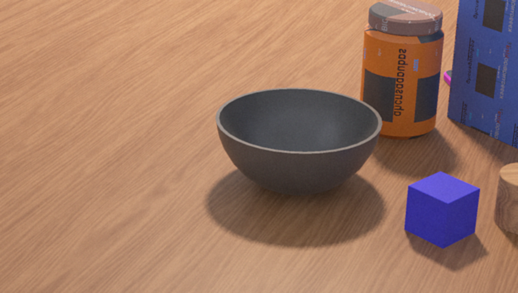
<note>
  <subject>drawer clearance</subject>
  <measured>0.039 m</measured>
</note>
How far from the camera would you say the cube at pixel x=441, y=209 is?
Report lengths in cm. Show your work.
Actual span ≈ 5.3 cm
Edges: (406, 205), (476, 214)
Span in the image = √((476 − 406)² + (214 − 205)²) = 71 px
Focal length ≈ 1030 px
Depth = focal length × actual span / span in the image = 1030 × 5.3 / 71 = 76.9 cm
